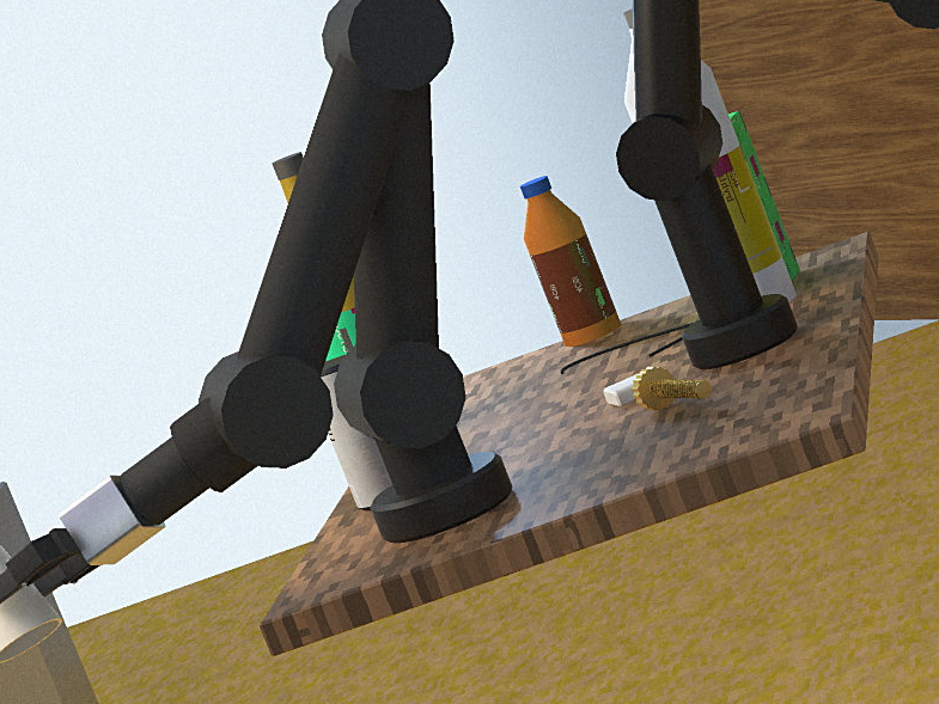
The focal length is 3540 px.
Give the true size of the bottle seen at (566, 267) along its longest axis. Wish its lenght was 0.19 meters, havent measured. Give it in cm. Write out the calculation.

Distance from the camera ≈ 356.6 cm
Opposite edges: (533, 179), (594, 339)
Size in the image = √((594 - 533)² + (339 - 179)²) = 171 px
Physical size = distance from the camera × size in the image / focal length = 356.6 × 171 / 3540 = 17.2 cm
